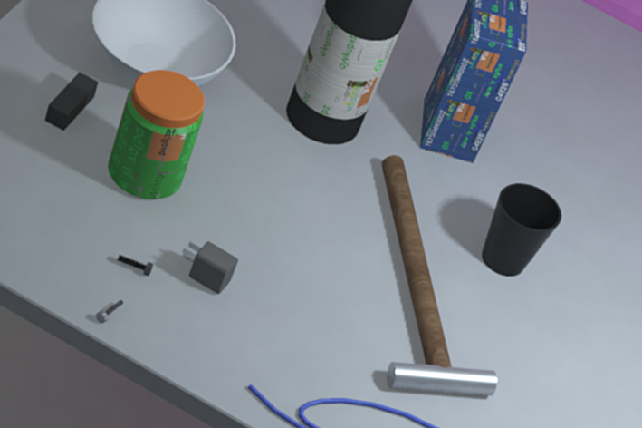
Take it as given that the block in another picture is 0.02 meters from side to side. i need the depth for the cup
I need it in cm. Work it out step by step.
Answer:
Actual span ≈ 6.2 cm
Opposite edges: (491, 221), (546, 240)
Apparent span = √((546 - 491)² + (240 - 221)²) = 58 px
Focal length ≈ 1960 px
Distance = focal length × actual span / apparent span = 1960 × 6.2 / 58 = 209.5 cm
